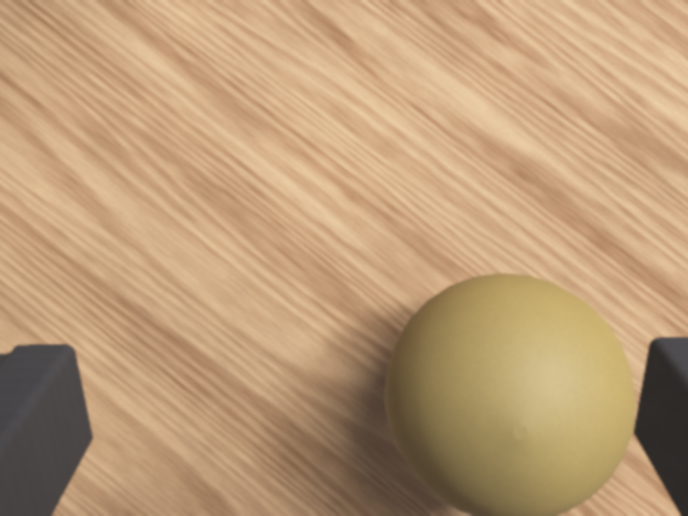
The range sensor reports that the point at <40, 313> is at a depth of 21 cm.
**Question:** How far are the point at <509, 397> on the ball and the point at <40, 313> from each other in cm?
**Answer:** 14.3

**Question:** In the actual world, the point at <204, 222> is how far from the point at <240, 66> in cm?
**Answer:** 4.5

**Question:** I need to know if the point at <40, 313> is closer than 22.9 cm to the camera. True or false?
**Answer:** true

